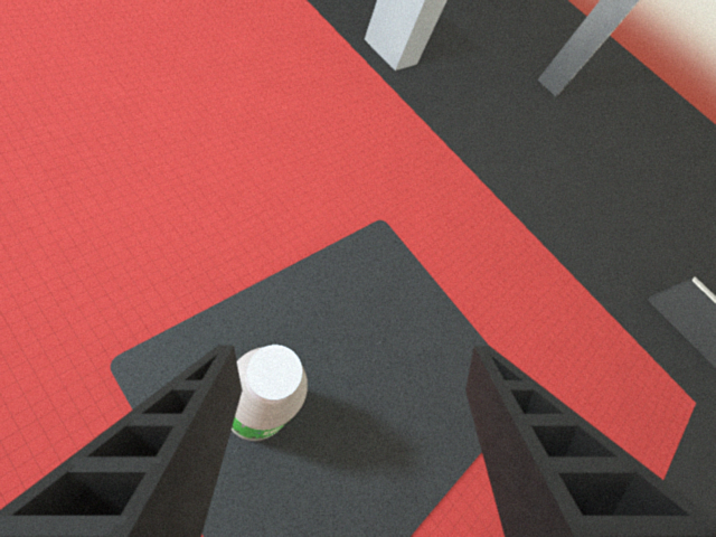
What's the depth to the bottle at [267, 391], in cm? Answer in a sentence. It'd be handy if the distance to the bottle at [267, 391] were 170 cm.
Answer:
It's roughly 21 cm from the lens.
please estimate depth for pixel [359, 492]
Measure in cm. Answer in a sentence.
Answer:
The depth is 30 cm.
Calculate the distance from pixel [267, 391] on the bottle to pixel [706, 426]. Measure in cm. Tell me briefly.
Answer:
Around 224 cm.
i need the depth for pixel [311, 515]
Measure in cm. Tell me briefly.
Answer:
About 29 cm from the camera.
